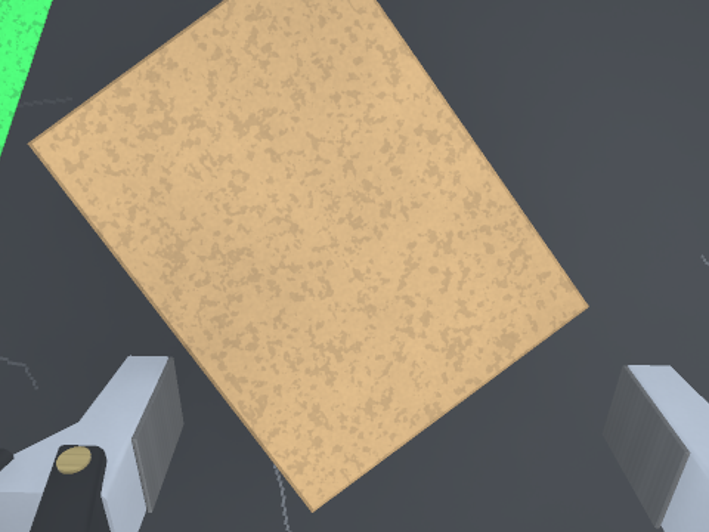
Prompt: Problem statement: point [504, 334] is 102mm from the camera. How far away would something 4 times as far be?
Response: 408mm.

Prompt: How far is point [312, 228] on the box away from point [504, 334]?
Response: Around 39mm.

